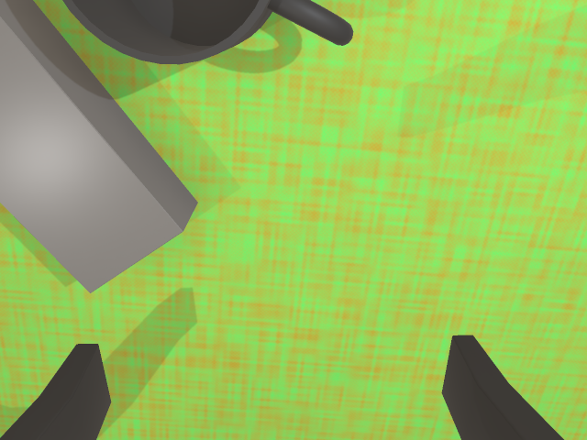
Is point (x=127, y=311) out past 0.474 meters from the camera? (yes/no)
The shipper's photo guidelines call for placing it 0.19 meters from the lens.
no
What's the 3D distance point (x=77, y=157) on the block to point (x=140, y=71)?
0.06 meters
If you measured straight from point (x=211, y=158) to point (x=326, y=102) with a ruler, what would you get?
0.072 meters
